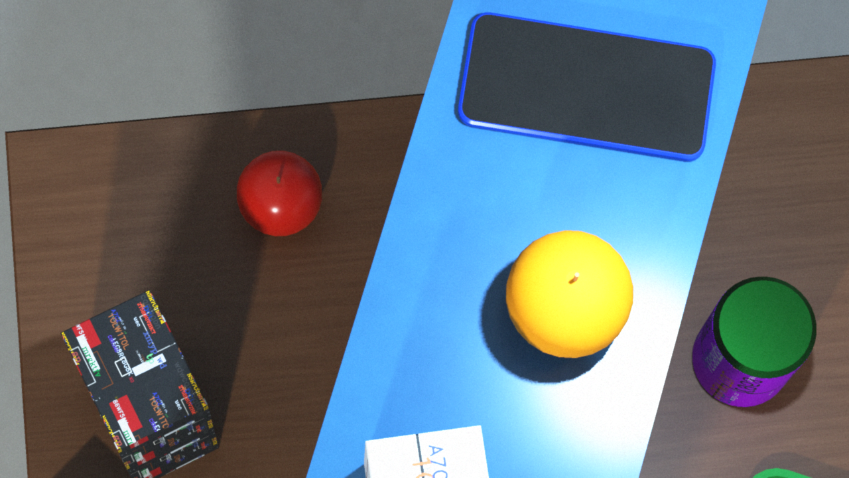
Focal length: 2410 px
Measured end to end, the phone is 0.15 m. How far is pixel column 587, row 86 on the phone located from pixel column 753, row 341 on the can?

roughly 0.36 m

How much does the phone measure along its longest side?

0.15 m

